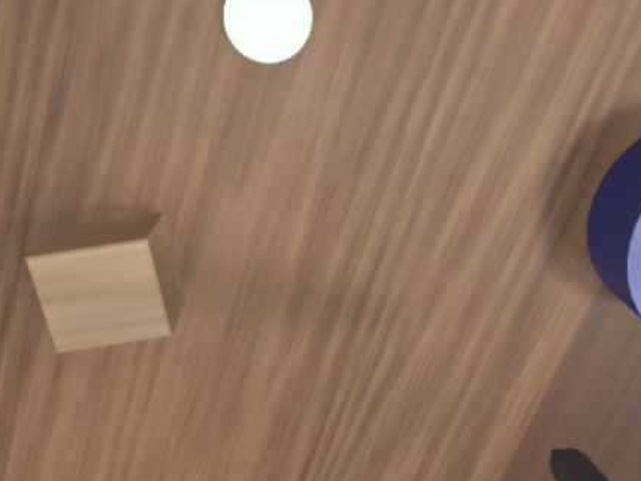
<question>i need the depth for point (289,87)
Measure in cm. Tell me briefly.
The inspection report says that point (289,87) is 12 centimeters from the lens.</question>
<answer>From what you told me, 12 centimeters.</answer>
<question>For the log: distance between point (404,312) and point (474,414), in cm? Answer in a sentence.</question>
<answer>It comes to 3.2 centimeters.</answer>
